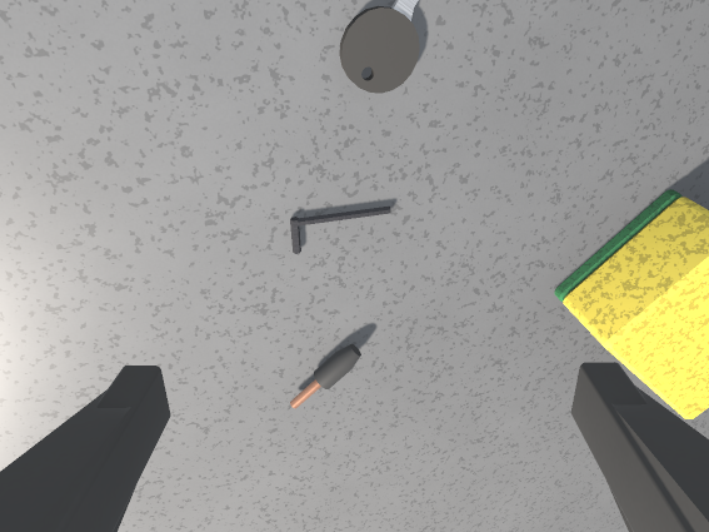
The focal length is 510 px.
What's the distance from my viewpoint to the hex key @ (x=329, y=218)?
~17.8 cm

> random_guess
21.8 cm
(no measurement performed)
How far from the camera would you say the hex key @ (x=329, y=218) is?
~17.8 cm

